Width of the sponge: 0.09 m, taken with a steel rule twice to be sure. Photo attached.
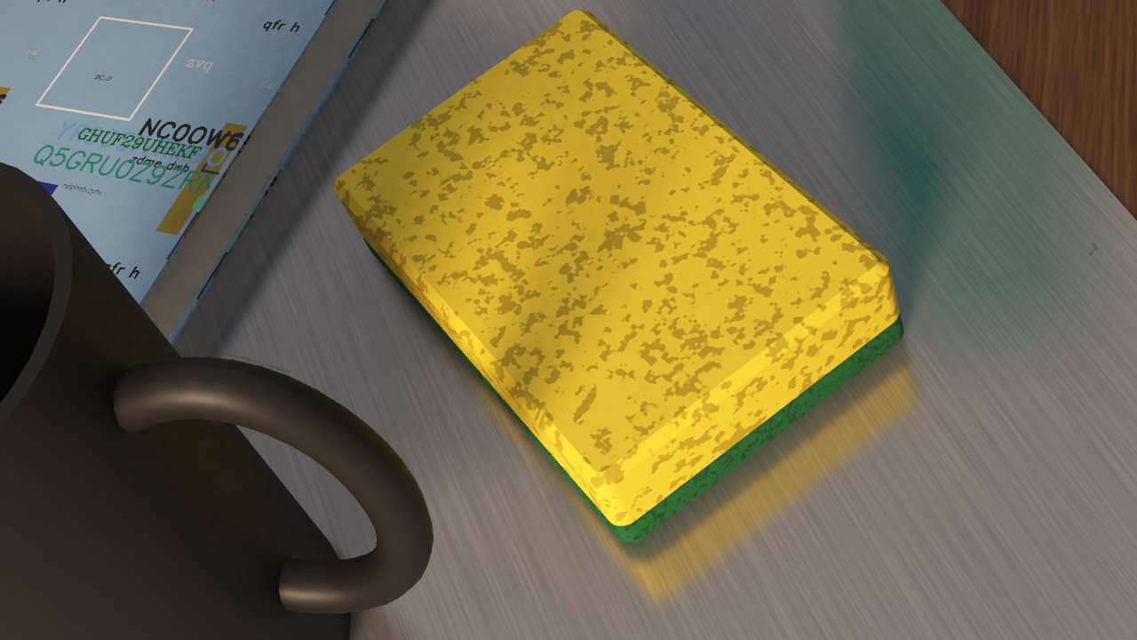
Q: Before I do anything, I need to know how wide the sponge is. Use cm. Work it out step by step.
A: Physical size ≈ 9.0 cm (from the question)
So the width is 9.0 cm.
